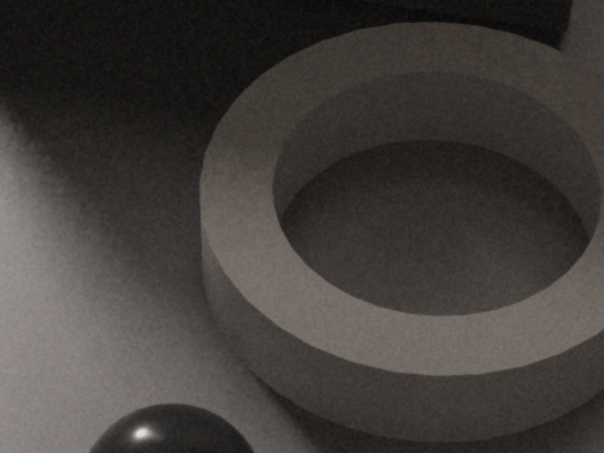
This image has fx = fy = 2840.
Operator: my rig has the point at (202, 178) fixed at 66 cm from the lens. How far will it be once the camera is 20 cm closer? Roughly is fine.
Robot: 46 cm
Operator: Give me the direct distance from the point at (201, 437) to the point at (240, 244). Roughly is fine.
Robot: 7 cm
